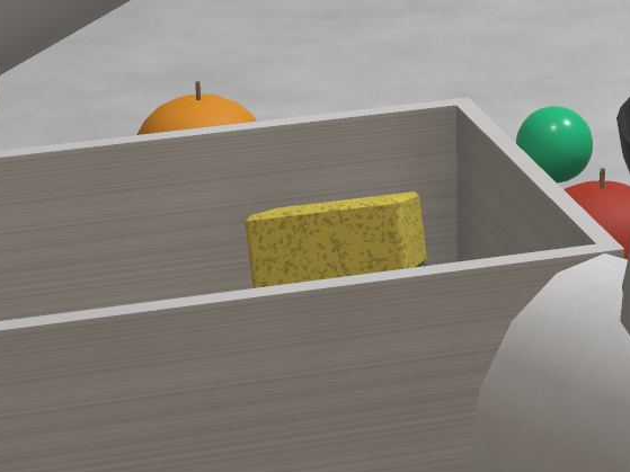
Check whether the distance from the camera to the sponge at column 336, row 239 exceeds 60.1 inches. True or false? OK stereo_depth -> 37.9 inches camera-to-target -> false
